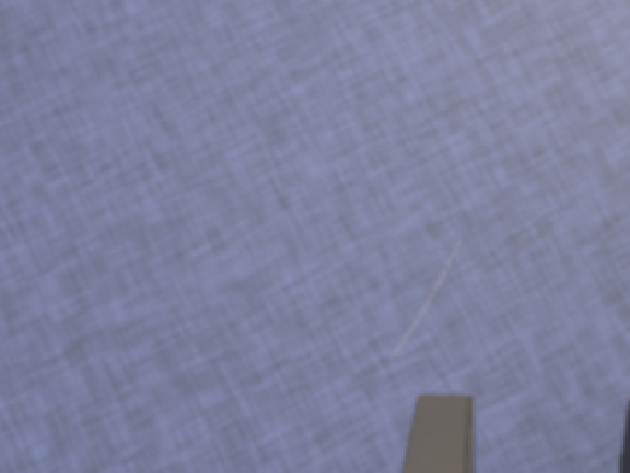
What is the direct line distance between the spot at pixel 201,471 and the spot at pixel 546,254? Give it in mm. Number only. 124
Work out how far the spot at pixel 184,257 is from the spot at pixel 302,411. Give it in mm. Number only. 60
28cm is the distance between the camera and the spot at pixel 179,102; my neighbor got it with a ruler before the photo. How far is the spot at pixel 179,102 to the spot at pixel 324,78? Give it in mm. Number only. 46
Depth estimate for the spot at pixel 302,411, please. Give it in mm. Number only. 259
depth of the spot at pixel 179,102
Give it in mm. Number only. 280
